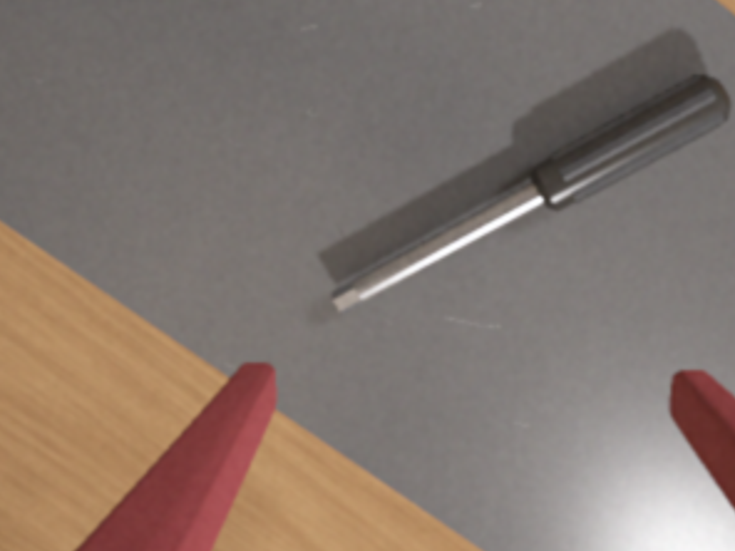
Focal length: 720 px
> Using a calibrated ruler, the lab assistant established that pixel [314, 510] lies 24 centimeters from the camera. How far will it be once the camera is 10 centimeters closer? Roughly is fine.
14 centimeters.
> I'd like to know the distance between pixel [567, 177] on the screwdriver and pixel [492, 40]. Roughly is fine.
4 centimeters.
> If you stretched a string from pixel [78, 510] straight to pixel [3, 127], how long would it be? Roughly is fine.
12 centimeters.
